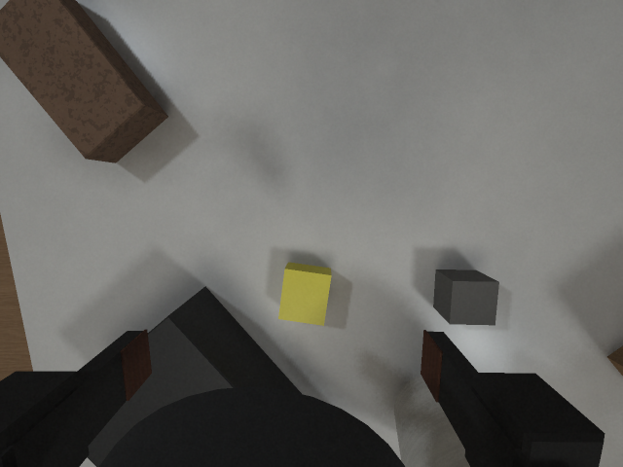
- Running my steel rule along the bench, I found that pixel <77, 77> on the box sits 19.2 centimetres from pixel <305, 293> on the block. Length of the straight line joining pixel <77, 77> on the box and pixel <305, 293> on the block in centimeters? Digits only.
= 19.2
